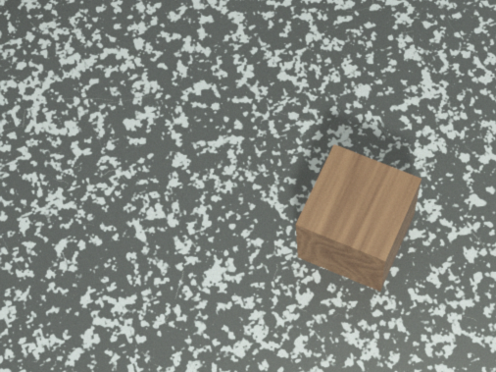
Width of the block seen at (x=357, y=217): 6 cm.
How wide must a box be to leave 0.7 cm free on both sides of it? 7.4 cm.
